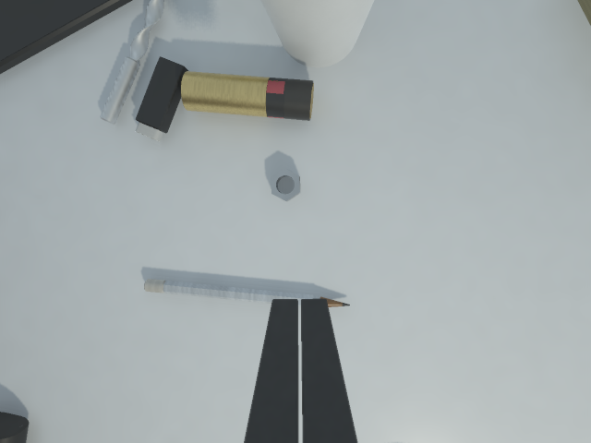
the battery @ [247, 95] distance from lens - 19.5 centimetres.
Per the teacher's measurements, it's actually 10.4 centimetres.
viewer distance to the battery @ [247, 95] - 10.4 centimetres.
